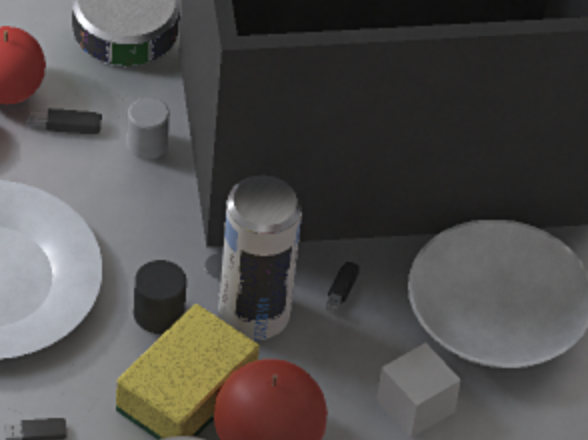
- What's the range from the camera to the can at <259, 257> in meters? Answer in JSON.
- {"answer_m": 2.14}
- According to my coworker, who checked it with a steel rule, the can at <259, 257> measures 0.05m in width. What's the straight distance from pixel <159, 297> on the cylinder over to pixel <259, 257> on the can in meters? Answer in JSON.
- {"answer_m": 0.09}
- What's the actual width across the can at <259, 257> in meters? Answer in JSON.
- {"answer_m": 0.05}
